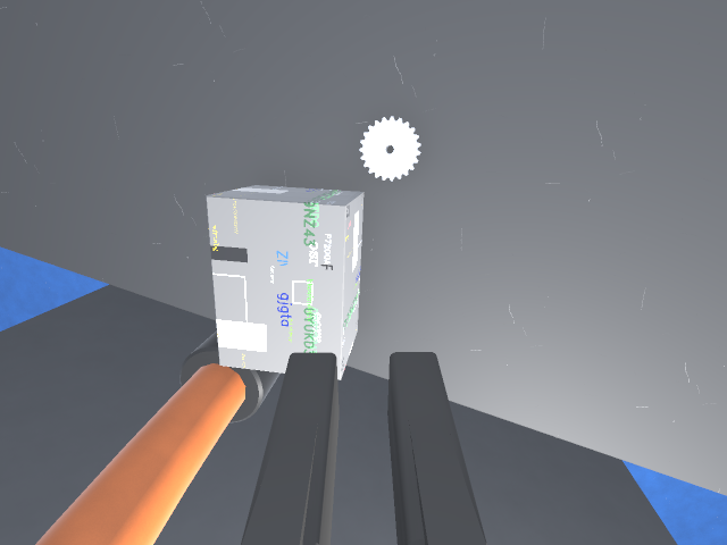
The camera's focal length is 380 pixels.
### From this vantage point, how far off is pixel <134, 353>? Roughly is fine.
29 inches

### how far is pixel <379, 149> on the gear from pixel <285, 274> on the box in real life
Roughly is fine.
5 inches

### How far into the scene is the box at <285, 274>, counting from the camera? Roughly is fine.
11 inches

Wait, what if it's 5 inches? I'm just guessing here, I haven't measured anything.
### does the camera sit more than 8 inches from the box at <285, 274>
yes

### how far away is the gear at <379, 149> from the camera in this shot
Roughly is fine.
12 inches

